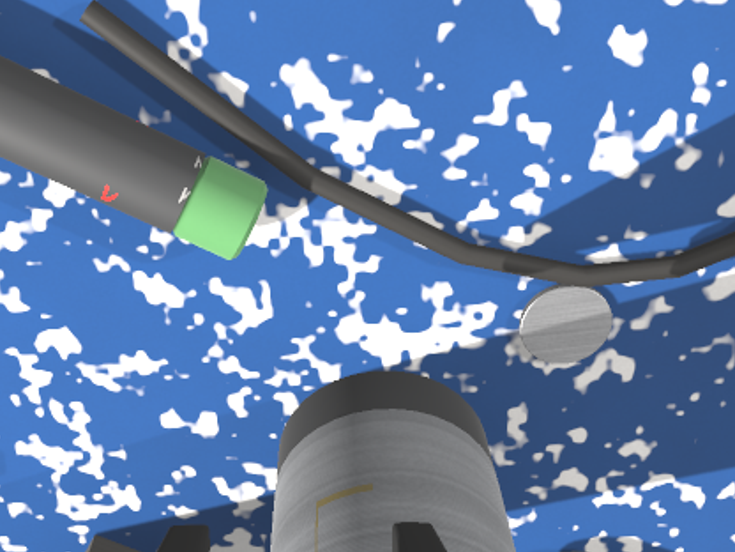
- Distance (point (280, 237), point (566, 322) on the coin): 6.5 cm.
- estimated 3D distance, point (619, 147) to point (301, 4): 6.8 cm.
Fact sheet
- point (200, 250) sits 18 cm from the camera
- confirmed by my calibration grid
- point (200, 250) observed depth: 18 cm.
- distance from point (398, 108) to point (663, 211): 5.9 cm.
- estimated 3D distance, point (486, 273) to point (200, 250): 6.2 cm.
